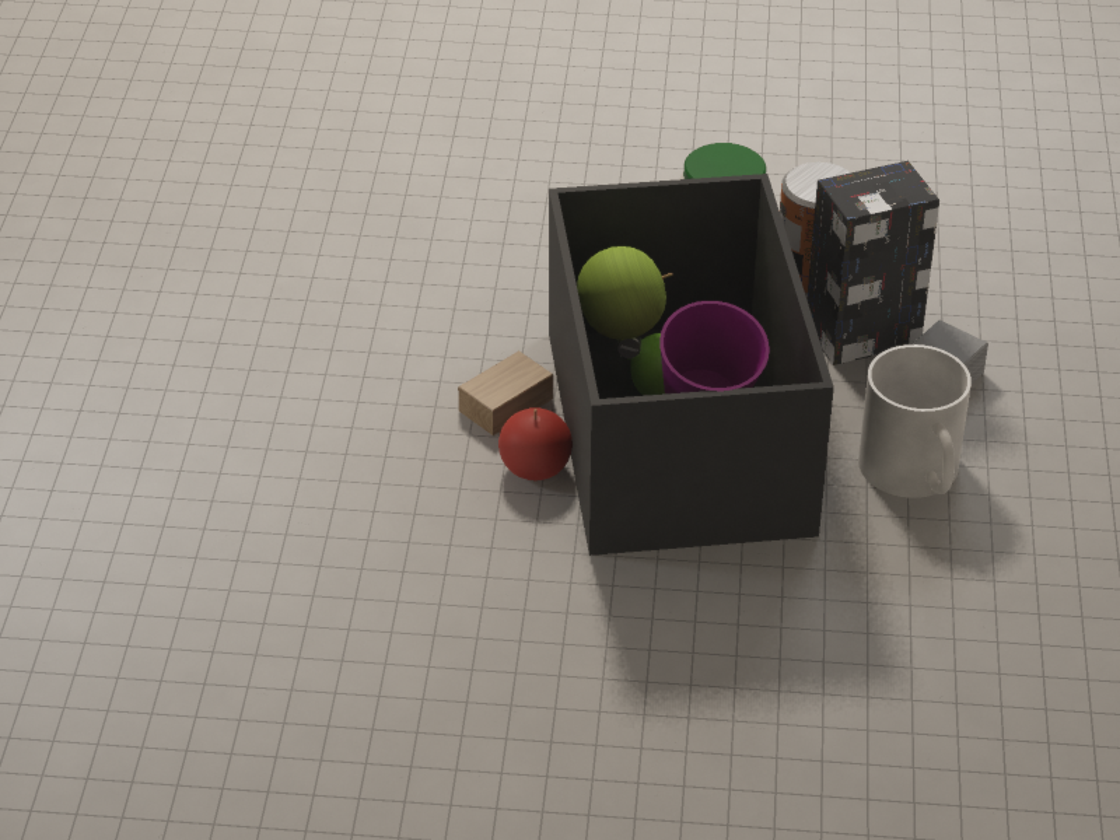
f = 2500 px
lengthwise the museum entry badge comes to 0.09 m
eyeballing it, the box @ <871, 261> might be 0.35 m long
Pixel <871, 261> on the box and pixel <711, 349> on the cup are 0.22 m apart.
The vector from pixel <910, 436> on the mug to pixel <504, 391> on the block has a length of 0.37 m.
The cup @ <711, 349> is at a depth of 2.13 m.
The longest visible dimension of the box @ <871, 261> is 0.18 m.
